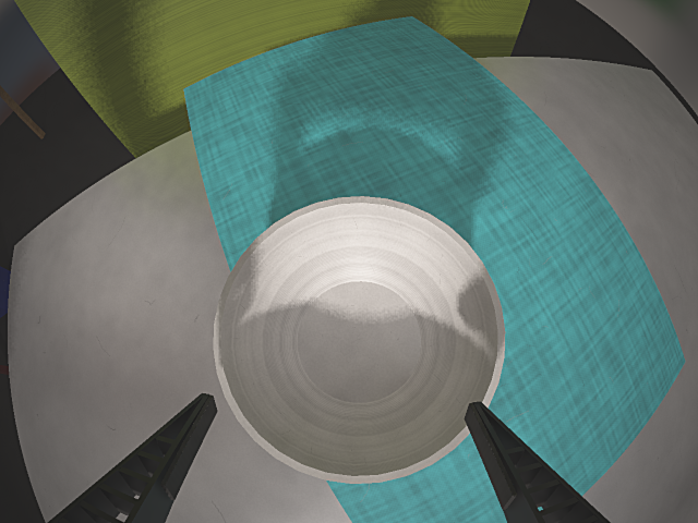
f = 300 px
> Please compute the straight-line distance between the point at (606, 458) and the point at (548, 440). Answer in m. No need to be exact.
Approximately 0.05 metres.
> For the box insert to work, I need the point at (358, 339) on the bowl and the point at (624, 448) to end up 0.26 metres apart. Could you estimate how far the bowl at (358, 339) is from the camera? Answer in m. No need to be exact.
Approximately 0.13 metres.
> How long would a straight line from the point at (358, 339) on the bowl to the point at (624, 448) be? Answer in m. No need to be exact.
Approximately 0.18 metres.
